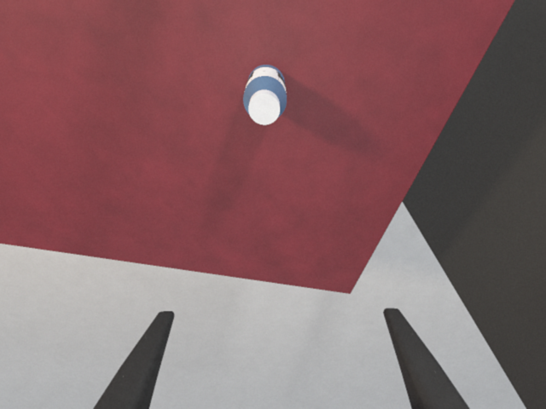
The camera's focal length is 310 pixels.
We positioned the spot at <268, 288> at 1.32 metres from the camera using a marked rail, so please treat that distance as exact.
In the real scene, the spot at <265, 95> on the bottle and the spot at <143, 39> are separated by 0.12 metres, point to point.
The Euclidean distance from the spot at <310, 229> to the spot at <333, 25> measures 0.21 metres.
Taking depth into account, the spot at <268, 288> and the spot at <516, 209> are 1.04 metres apart.
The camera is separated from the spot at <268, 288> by 1.32 metres.
